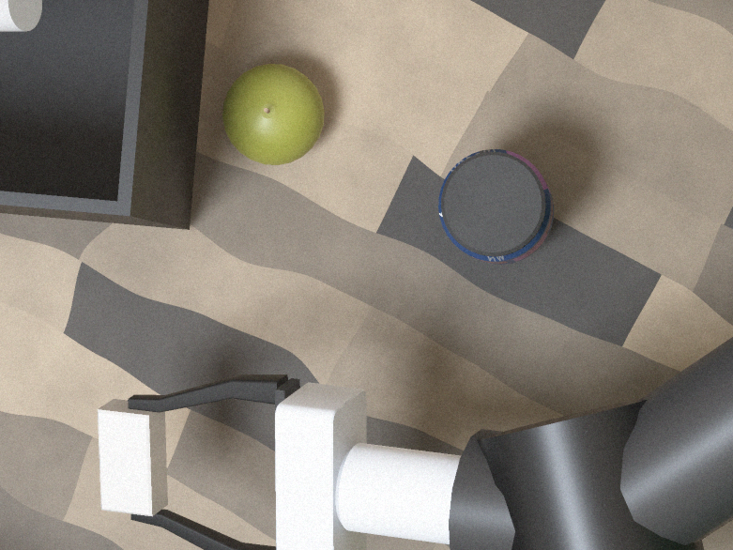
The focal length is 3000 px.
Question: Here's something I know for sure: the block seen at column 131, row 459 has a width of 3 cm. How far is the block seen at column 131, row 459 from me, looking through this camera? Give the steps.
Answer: Actual size ~ 3.0 cm (your figure)
Endpoints: (99, 458), (165, 456)
Size in pixels = sqrt((165 - 99)**2 + (458 - 456)**2) = 66 px
Distance from the camera = focal length * actual size / size in pixels = 3000 * 3.0 / 66 = 136.4 cm
